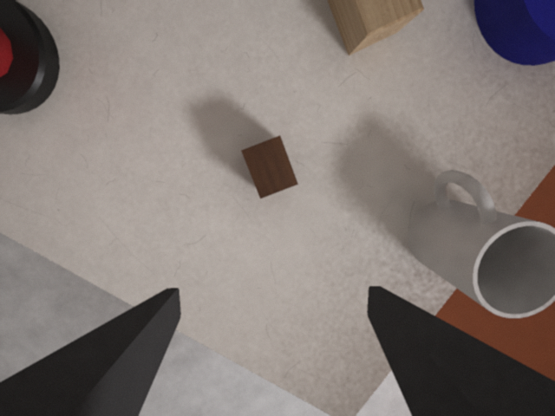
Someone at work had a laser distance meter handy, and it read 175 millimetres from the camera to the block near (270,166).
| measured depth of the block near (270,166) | 175 millimetres |
